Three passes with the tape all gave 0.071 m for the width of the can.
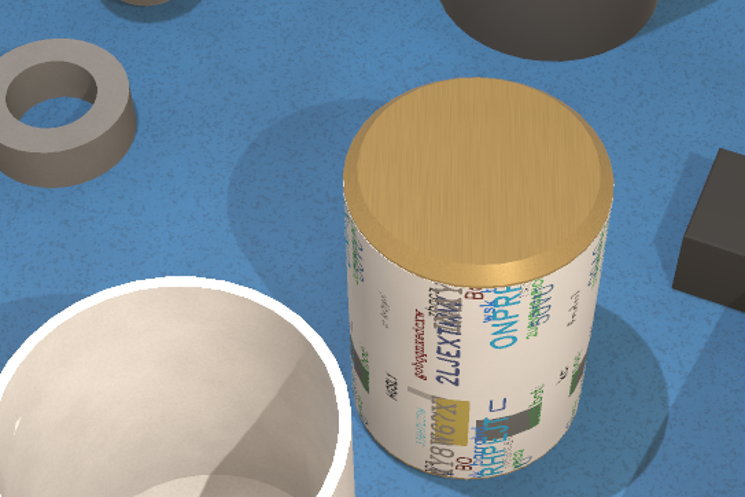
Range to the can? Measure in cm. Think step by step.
True size = 7.1 cm, as given
Edges: (347, 278), (598, 278)
Apparent size = 598 − 347 = 251 px
Focal length ≈ 1650 px
Distance from the camera = focal length × true size ÷ apparent size = 1650 × 7.1 ÷ 251 = 46.7 cm
